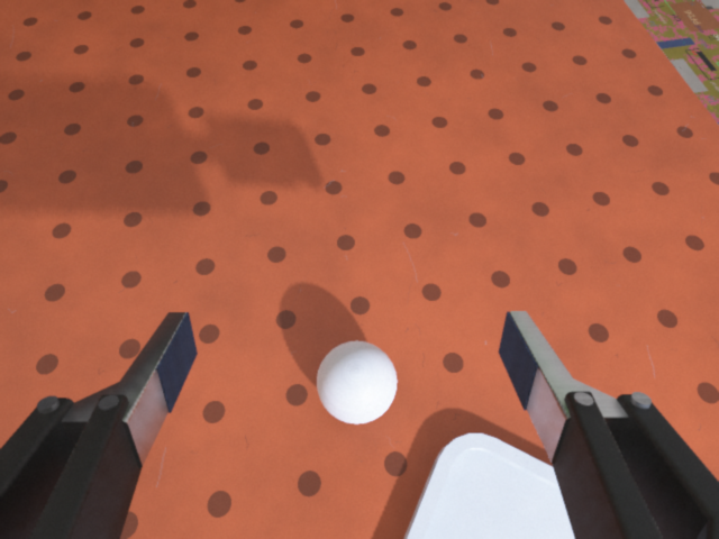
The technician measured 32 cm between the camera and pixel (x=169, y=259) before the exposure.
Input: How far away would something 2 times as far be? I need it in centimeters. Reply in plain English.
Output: That comes to 64 cm.
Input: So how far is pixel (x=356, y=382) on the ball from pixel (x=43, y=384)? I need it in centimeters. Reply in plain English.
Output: 20 cm
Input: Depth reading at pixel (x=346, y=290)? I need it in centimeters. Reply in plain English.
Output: 31.1 cm.
